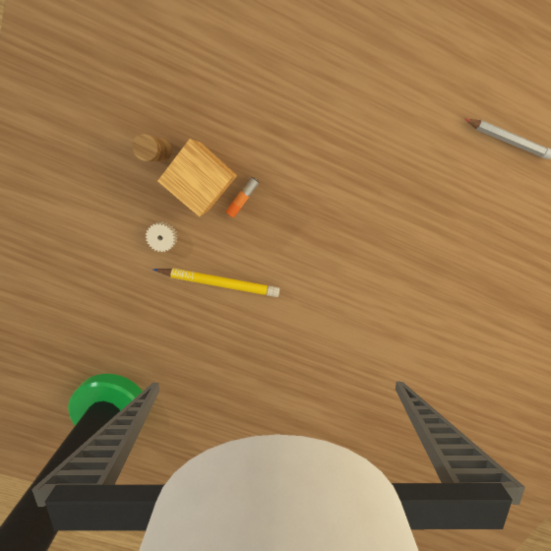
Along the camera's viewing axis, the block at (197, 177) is 28.8 centimeters out.
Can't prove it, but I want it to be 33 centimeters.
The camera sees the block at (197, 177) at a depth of 28.8 centimeters.
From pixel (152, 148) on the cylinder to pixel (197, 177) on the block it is 4.5 centimeters.
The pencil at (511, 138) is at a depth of 31.6 centimeters.
